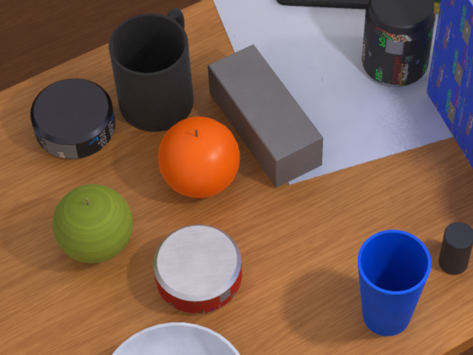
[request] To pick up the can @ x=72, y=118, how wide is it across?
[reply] 0.08 m
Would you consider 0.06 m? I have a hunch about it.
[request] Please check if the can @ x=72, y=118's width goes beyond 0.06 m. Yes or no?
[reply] Yes
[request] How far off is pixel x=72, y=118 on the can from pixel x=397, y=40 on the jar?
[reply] 0.35 m
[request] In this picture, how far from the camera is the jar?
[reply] 1.34 m
